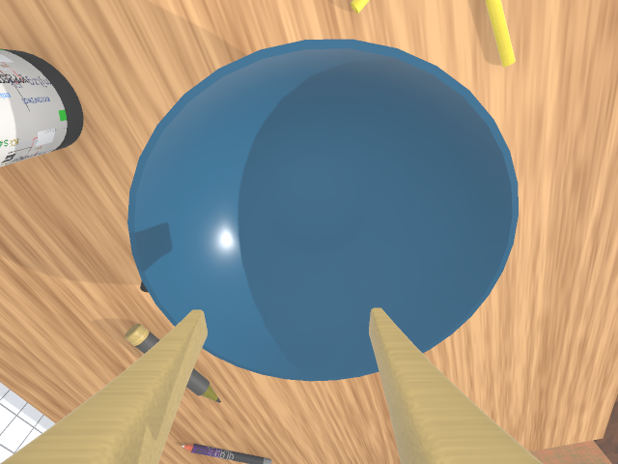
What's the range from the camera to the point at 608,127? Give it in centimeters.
19.7
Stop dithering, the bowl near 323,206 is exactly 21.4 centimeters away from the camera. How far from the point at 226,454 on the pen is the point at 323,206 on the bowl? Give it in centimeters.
36.7
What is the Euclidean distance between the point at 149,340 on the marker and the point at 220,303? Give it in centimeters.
11.9
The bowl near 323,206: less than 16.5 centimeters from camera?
No.
